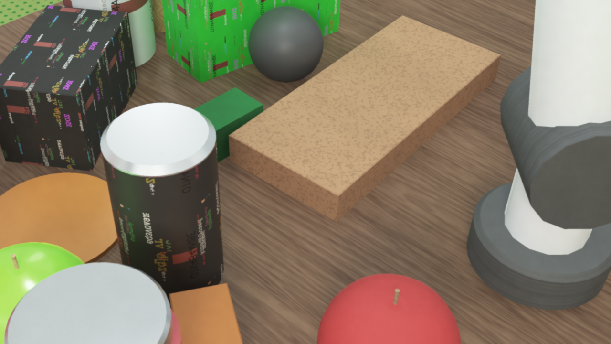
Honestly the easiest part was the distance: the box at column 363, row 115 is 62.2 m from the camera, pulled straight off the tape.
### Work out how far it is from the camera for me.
That 62.2 m doesn't fit this picture. I'd estimate 62.2 centimetres.

